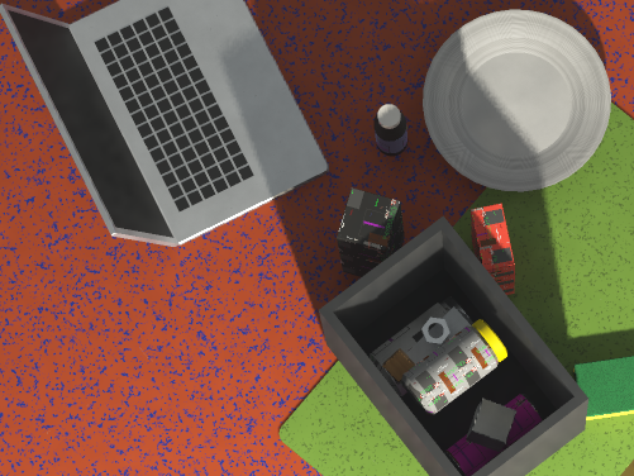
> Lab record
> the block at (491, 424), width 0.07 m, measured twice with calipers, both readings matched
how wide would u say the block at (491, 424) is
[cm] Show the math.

Physical span ≈ 7.0 cm, as given
Answer: 7.0 cm
